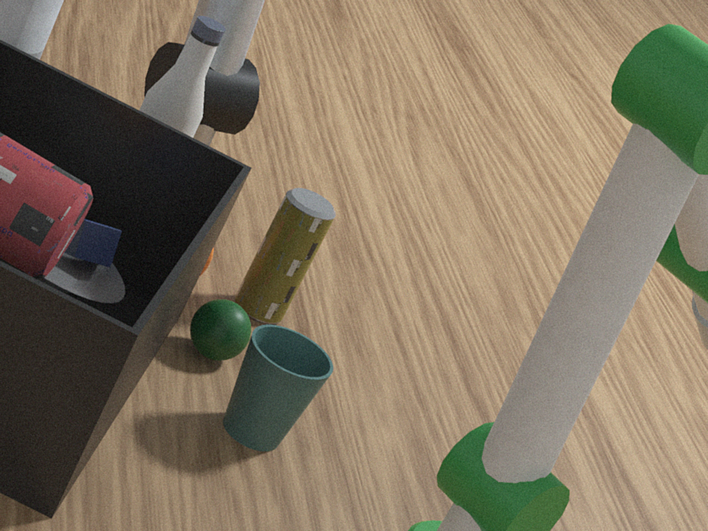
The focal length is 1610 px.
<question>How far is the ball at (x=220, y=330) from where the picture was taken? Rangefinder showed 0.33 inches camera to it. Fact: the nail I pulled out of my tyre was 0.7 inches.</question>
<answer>That 0.33 inches doesn't fit this picture. I'd estimate 57.7 inches.</answer>
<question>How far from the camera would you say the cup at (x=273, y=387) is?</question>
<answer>53.6 inches</answer>
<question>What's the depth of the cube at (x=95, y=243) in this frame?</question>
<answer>54 inches</answer>
